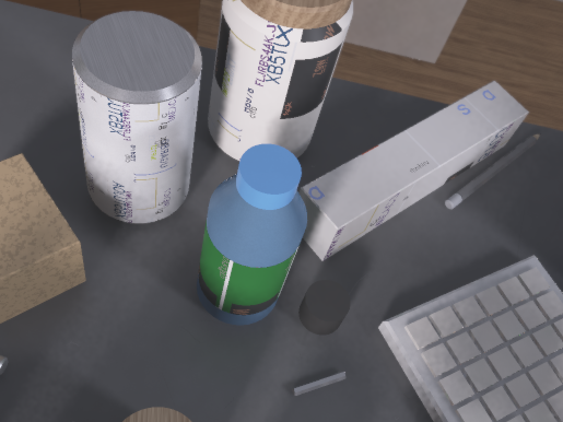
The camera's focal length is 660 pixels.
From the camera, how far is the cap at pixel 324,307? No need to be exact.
16 inches or so.
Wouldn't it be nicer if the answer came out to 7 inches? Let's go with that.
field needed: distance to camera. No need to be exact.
The camera is 16 inches from the cap at pixel 324,307.
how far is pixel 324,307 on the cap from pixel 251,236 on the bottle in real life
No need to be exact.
Estimated: 4 inches.
